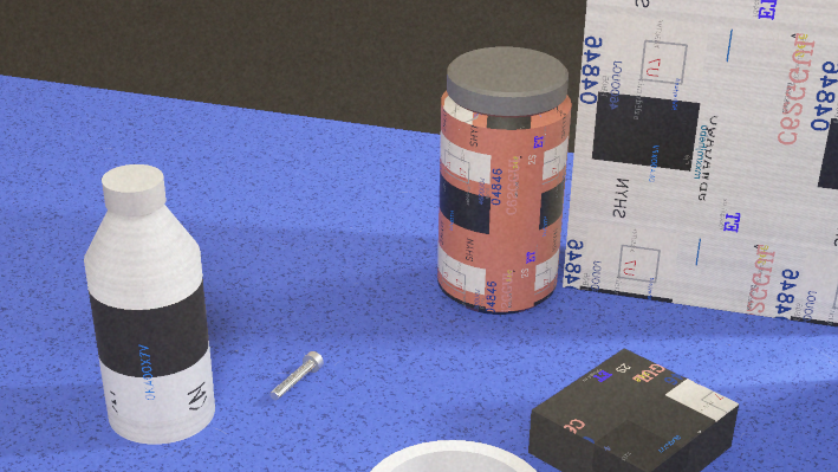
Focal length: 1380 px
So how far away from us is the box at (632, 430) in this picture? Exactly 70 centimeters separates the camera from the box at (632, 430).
70 centimeters

